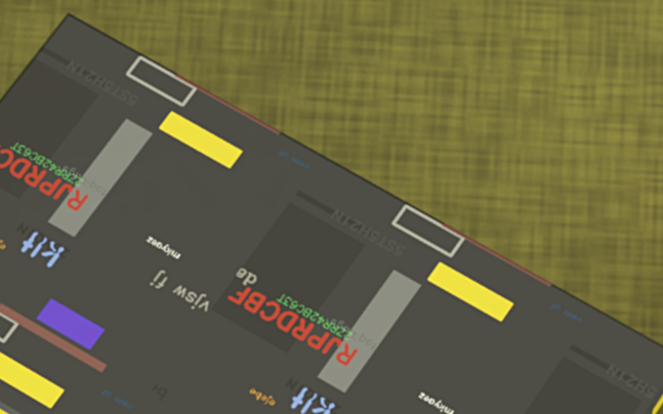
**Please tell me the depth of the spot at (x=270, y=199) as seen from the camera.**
68.8cm

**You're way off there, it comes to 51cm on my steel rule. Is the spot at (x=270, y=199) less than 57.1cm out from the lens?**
yep

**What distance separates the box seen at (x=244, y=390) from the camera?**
49.8cm

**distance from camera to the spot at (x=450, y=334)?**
50.2cm

